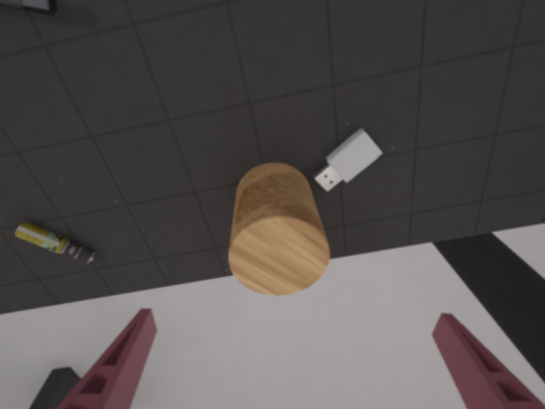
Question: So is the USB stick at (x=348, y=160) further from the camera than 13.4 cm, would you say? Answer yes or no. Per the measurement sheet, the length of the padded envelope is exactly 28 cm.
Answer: Yes

